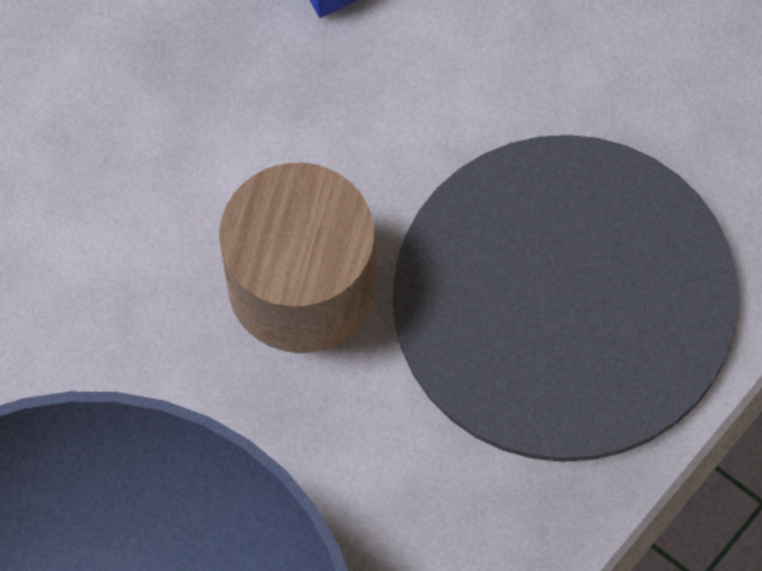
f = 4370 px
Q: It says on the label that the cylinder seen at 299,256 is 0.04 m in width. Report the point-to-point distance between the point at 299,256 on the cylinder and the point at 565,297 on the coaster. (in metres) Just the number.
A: 0.08
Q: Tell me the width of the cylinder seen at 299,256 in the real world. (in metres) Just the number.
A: 0.04
